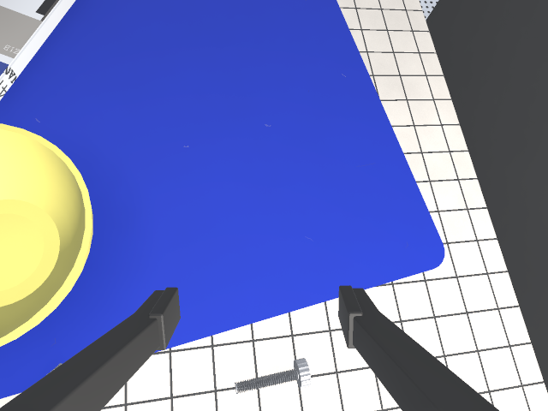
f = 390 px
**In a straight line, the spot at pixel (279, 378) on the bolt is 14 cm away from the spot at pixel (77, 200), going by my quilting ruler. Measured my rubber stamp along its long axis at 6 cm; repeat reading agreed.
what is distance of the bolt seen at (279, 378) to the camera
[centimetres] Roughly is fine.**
20 cm.

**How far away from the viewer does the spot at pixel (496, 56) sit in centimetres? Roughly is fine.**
51 cm.

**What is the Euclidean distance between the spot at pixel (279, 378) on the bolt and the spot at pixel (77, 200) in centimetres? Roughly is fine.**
14 cm.

